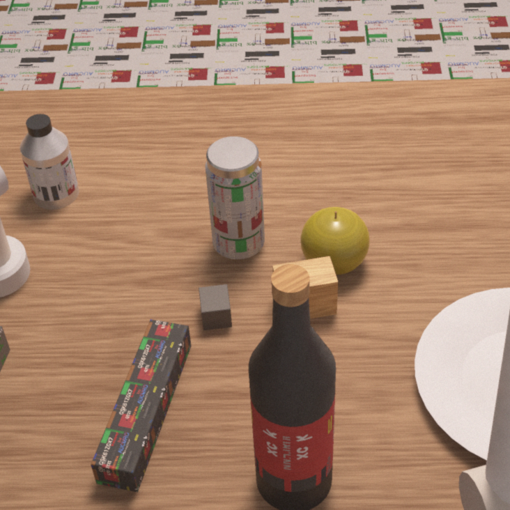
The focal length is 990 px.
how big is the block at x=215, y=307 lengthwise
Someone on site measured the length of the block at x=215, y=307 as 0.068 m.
0.068 m

